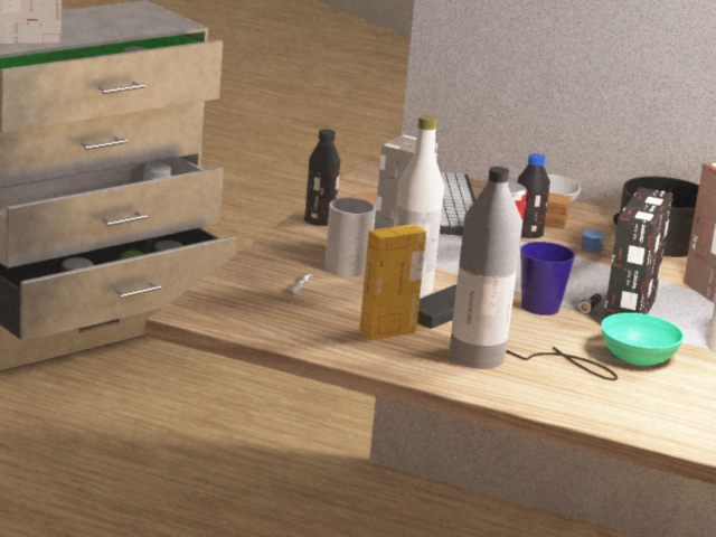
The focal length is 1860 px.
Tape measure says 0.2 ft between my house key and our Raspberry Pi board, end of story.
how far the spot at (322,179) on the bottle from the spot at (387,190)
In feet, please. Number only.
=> 0.5
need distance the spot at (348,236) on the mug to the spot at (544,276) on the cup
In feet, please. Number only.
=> 1.1
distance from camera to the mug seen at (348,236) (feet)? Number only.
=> 10.3
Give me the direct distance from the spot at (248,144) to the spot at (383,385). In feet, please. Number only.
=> 11.4
